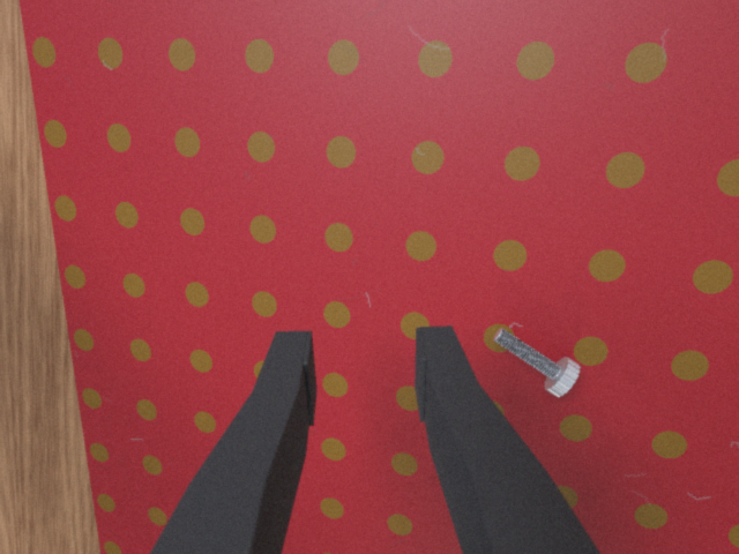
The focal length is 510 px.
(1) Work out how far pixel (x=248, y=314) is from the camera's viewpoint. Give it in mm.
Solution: 225 millimeters.
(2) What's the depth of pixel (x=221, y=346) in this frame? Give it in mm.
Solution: 234 millimeters.
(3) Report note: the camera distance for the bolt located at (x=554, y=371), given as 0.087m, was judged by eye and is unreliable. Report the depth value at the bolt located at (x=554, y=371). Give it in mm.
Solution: 186 millimeters.
